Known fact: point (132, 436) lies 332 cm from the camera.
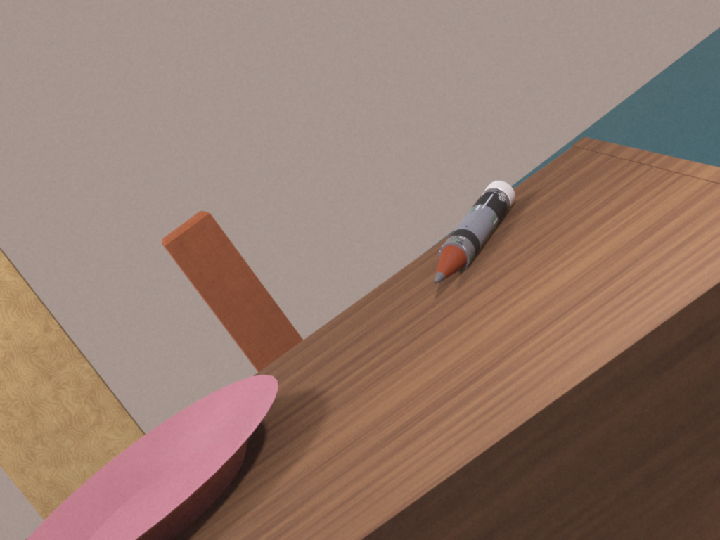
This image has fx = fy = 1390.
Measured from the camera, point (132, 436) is 332 cm away.
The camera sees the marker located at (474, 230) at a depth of 86 cm.
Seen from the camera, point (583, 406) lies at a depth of 58 cm.
